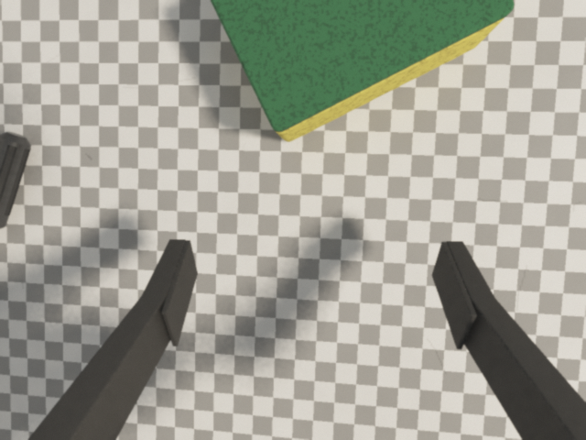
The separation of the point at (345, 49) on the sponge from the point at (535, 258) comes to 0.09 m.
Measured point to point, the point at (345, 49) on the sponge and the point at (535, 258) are 0.09 m apart.
